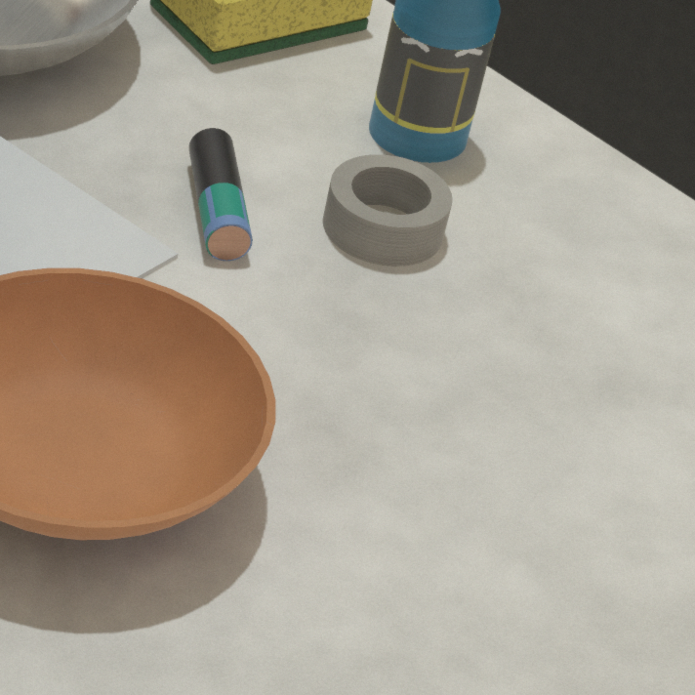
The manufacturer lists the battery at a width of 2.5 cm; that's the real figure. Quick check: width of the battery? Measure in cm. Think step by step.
True span = 2.5 cm (your figure)
No estimate is needed, so the answer is 2.5 cm.
